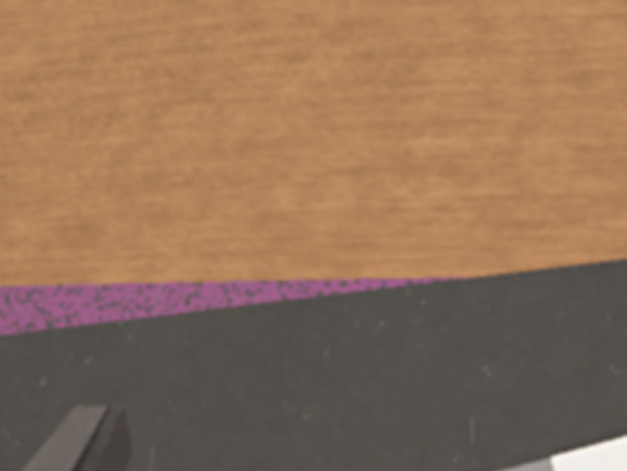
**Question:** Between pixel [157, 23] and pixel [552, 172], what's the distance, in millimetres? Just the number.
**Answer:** 952

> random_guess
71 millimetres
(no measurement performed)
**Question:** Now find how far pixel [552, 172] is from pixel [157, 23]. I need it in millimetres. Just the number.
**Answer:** 952

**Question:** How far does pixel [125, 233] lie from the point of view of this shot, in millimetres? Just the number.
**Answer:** 1788

